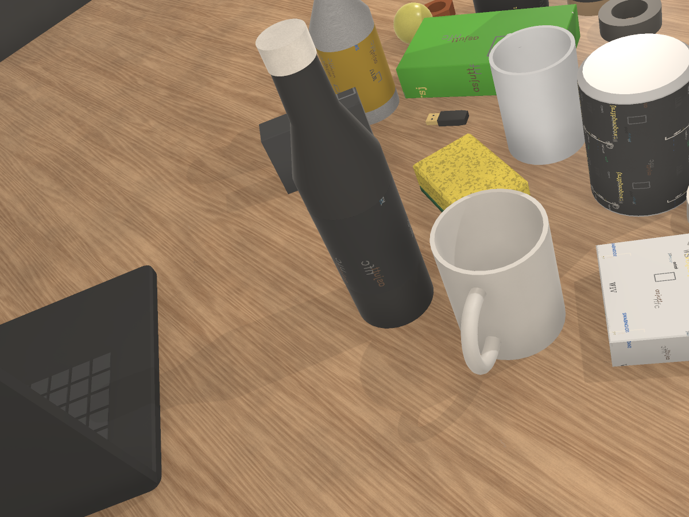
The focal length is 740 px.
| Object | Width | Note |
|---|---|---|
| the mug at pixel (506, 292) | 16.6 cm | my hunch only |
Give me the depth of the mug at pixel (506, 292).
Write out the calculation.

Physical span ≈ 7.0 cm
Endpoints: (446, 293), (555, 260)
Apparent span = sqrt((555 - 446)^2 + (293 - 260)^2) = 114 px
Depth = focal length * physical span / apparent span = 740 * 7.0 / 114 = 45.4 cm
